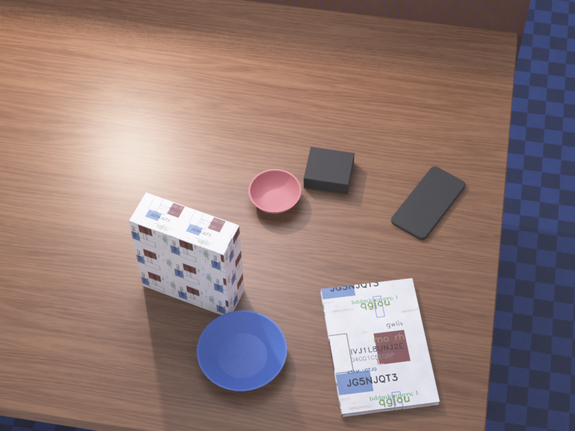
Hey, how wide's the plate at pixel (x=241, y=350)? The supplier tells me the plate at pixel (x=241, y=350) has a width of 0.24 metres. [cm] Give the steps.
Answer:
Real span = 24.0 cm (from the question)
No estimate is needed, so the answer is 24.0 cm.
